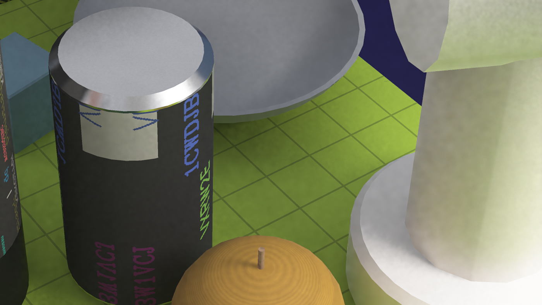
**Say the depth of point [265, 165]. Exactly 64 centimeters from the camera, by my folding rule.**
It's 64 centimeters, as stated.

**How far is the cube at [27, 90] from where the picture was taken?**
62 centimeters from the camera.

